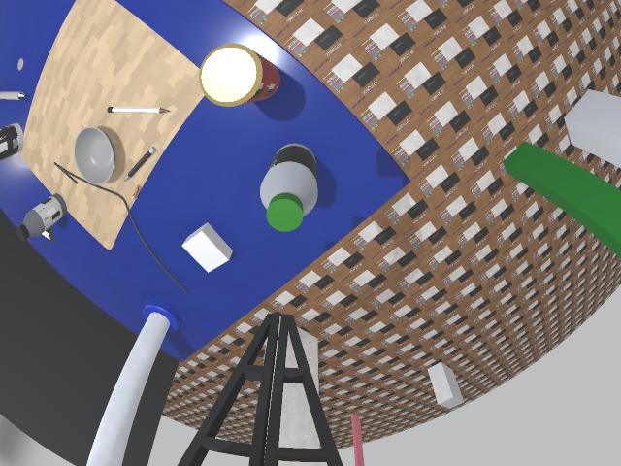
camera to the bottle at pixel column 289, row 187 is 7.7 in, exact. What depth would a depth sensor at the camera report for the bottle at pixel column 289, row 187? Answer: 7.7 in
